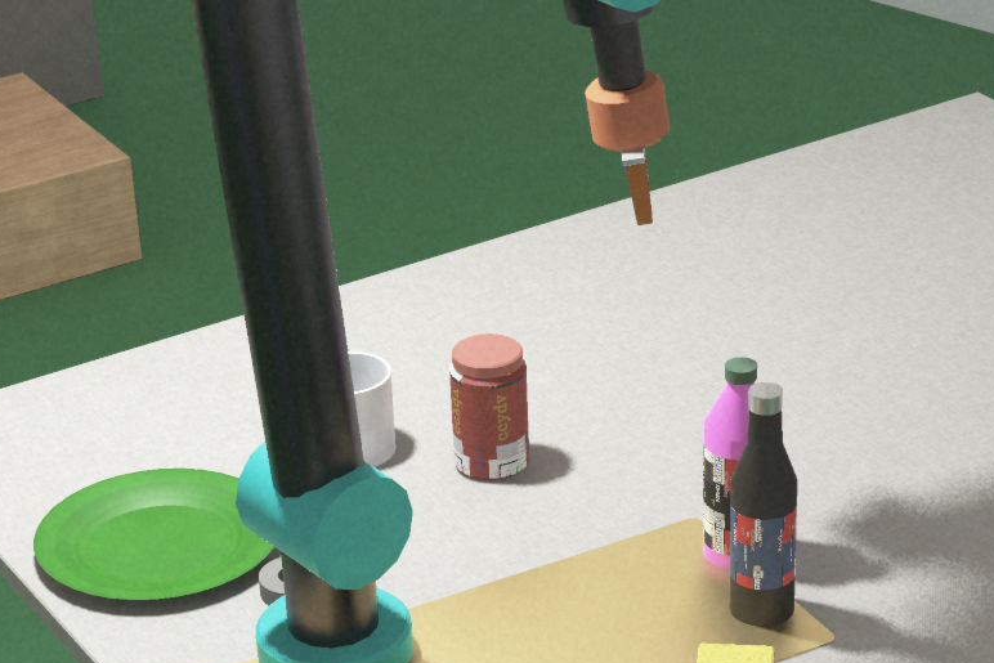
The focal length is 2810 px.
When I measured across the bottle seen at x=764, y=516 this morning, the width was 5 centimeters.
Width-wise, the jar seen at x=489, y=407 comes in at 6 centimeters.
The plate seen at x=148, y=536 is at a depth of 233 centimeters.
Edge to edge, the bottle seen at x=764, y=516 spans 5 centimeters.
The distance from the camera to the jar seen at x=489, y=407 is 235 centimeters.
